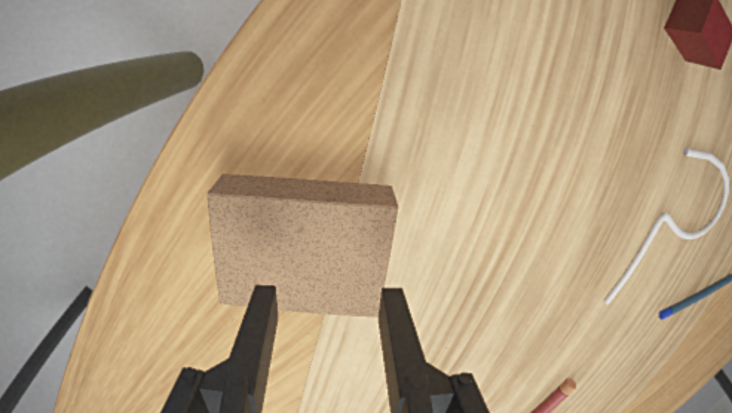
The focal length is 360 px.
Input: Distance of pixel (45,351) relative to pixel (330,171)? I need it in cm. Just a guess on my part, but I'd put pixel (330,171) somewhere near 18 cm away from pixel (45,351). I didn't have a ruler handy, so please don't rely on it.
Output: Approx. 112.1 cm.
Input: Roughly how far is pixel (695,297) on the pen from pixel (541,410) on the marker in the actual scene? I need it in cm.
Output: Approx. 18.8 cm.
